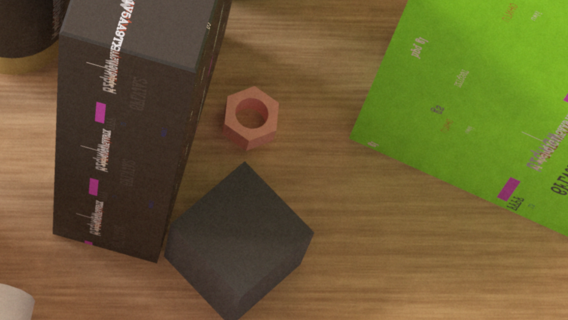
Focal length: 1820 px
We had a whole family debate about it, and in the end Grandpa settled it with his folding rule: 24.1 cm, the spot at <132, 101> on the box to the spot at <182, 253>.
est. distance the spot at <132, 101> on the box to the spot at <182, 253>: 24.1 cm
